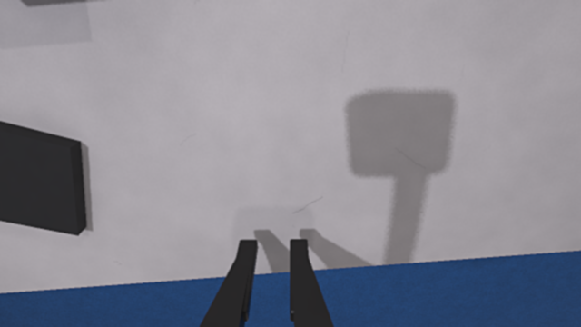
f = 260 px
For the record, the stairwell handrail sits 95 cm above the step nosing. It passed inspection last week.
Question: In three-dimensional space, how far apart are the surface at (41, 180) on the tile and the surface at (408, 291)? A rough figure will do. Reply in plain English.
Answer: Roughly 171 cm in a straight line.

